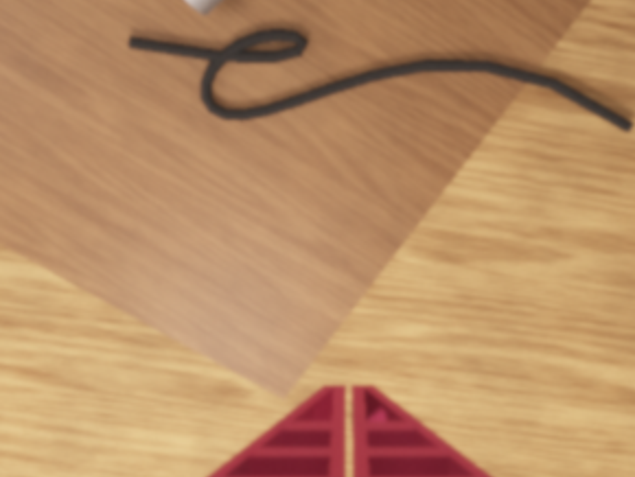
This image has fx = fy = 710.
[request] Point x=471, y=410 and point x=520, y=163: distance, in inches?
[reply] 6
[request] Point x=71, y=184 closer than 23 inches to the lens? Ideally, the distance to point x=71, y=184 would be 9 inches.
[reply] yep
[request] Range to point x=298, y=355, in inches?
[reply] 16
